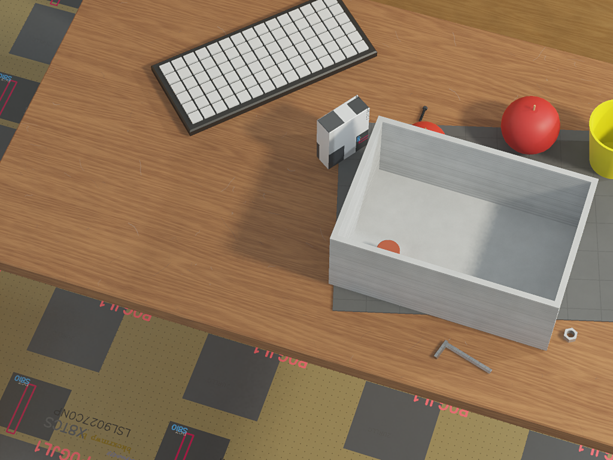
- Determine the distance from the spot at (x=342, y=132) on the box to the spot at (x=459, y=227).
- 20 centimetres.
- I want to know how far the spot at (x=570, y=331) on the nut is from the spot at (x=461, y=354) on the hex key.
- 15 centimetres.
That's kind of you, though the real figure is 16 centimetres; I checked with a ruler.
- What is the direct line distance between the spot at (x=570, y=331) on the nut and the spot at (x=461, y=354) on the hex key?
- 16 centimetres.
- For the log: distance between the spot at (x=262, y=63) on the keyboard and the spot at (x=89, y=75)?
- 27 centimetres.
